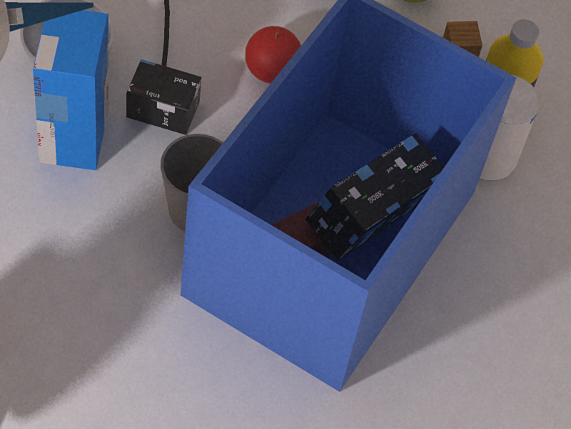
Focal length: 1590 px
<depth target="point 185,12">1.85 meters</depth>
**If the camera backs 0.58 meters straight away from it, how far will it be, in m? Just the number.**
2.43

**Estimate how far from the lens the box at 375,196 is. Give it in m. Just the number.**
1.6

